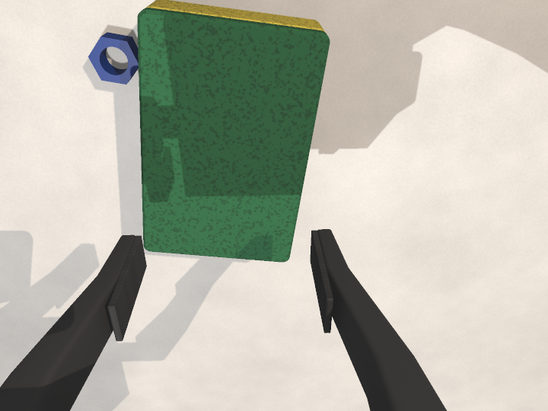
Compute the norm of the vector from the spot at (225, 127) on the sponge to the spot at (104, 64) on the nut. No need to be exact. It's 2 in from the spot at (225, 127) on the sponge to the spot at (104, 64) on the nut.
Going straight from the spot at (225, 127) on the sponge to the spot at (104, 64) on the nut covers 2 in.
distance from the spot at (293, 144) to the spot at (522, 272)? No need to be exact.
As the crow flies, the spot at (293, 144) to the spot at (522, 272) is 6 in.
